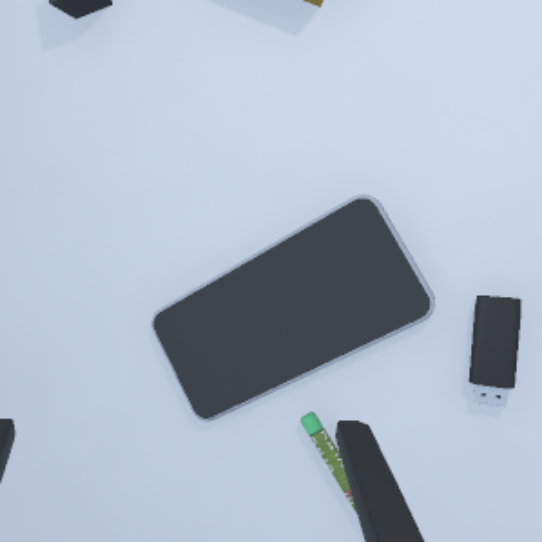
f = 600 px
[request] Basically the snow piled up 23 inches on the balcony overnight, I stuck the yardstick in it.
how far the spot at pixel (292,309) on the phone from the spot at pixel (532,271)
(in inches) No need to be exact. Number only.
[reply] 4
